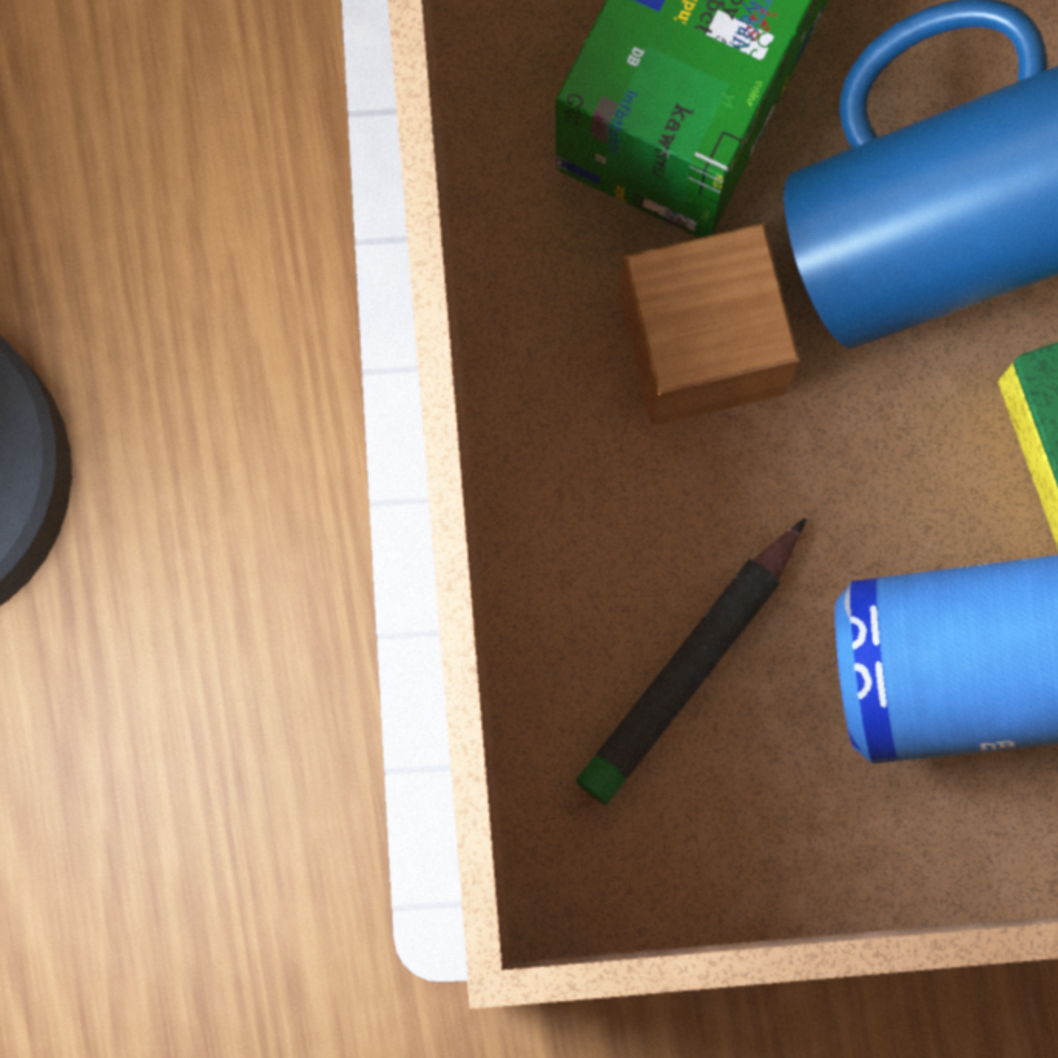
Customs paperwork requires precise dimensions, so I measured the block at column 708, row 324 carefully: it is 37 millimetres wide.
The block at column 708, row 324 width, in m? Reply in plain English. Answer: 0.037 metres
